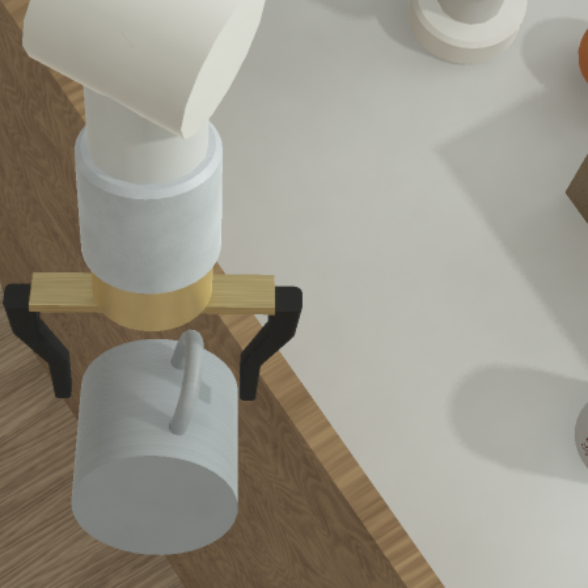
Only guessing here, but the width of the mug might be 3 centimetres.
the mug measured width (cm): 8.9
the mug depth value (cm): 86.5
